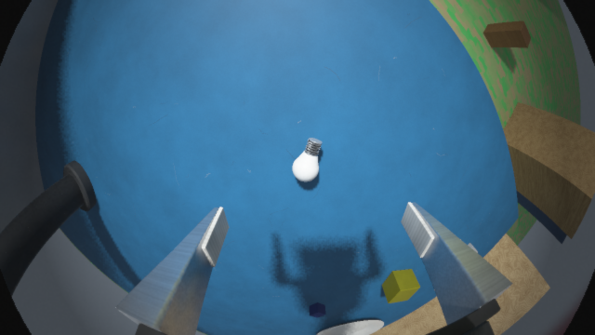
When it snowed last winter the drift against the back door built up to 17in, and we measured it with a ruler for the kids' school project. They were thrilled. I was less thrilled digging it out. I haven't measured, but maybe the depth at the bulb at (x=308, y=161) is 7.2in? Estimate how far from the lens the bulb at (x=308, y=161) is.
about 6in
